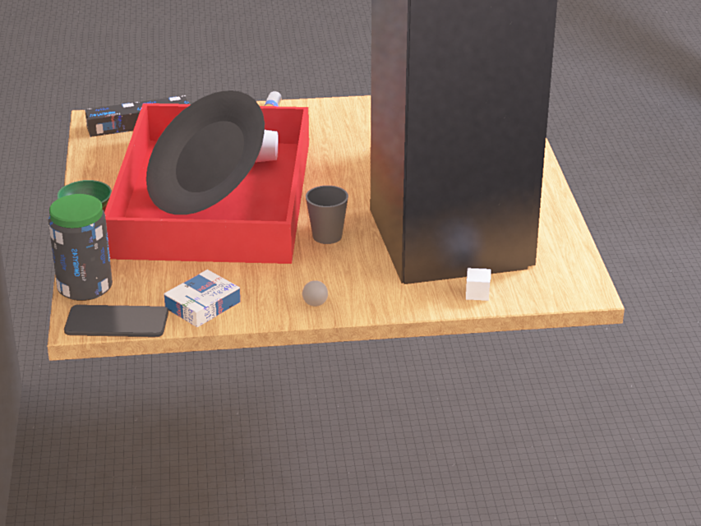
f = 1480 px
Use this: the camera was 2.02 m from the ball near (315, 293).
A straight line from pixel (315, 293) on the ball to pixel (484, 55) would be 0.39 m long.
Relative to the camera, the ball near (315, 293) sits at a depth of 2.02 m.
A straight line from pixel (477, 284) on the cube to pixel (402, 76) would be 0.31 m long.
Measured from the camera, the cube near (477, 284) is 2.04 m away.
